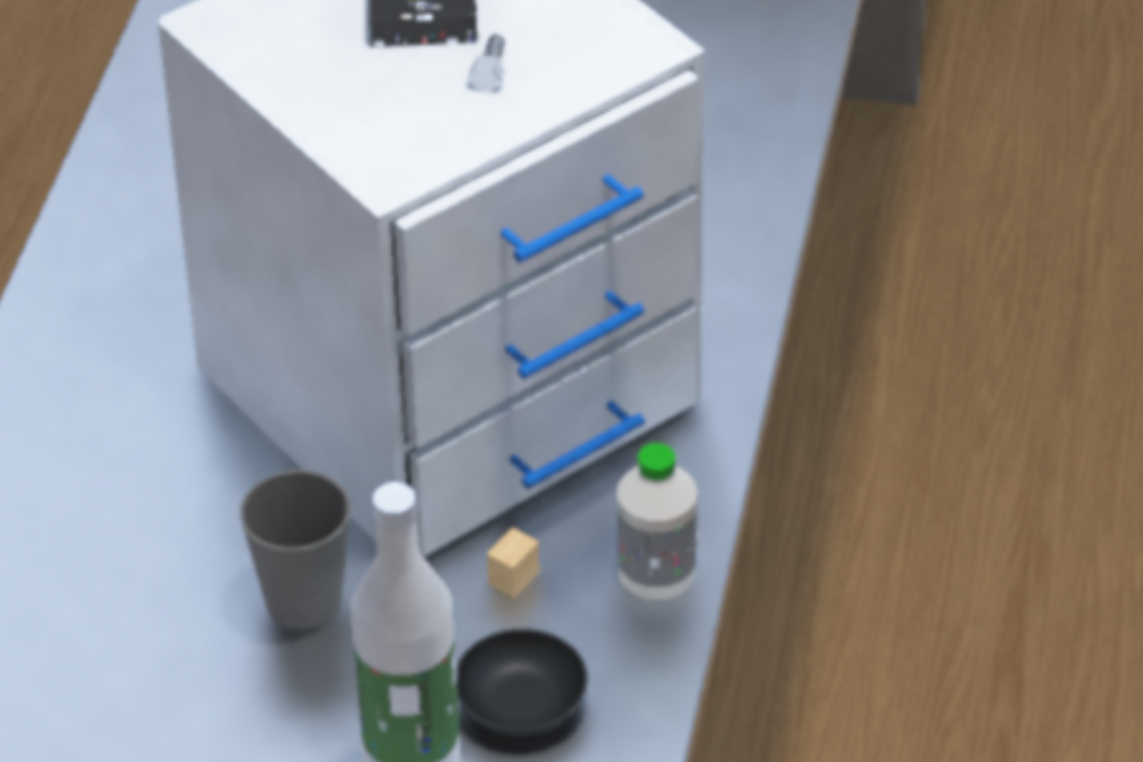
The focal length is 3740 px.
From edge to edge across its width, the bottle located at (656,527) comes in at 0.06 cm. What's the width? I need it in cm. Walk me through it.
0.06 cm can't be right, so I'll go by the picture.
Distance ≈ 302.0 cm
Edge pixels: (618, 520), (694, 520)
Size in pixels = 694 - 618 = 76 px
Actual size = distance × size in pixels / focal length = 302.0 × 76 / 3740 = 6.1 cm
